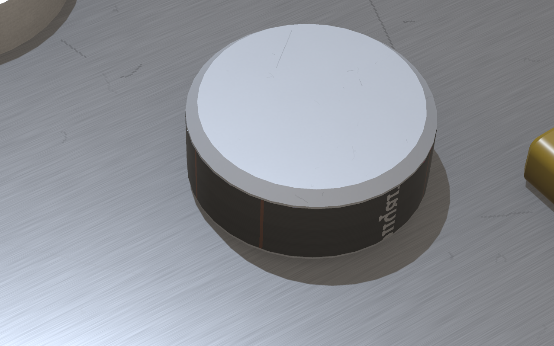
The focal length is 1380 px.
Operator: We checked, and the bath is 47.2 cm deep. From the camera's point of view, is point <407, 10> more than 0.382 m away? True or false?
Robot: True.
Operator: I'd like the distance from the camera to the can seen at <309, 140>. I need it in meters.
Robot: Approximately 0.45 m.
